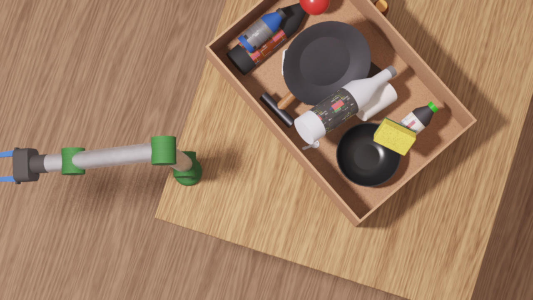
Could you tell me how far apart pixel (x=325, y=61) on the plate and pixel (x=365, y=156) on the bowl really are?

Approximately 0.3m

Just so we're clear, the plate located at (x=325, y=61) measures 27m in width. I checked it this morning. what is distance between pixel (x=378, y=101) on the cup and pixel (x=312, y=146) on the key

Approximately 0.22m

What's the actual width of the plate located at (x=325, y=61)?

Roughly 0.23m. The 27m figure must have the wrong number or unit.

